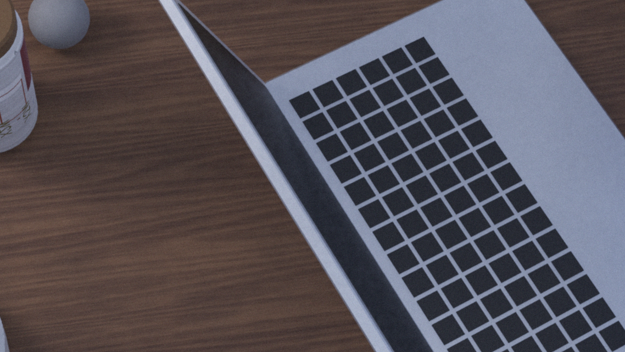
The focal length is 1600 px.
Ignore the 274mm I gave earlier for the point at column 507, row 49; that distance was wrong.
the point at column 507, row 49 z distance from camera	1148mm.
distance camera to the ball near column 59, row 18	1105mm.
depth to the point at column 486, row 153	1109mm.
